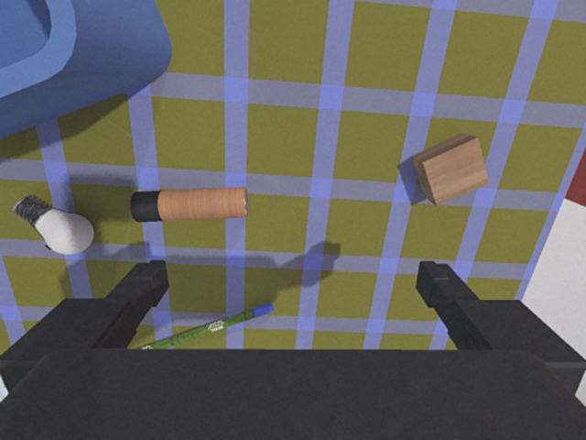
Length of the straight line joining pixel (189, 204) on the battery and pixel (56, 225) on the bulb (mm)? 76 millimeters
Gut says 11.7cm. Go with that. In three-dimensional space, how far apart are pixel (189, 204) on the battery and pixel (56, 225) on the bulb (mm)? 76 millimeters
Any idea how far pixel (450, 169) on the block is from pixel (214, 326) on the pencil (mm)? 185 millimeters
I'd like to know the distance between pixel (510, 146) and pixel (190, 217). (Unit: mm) 195 millimeters
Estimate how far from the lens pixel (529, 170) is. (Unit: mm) 202 millimeters
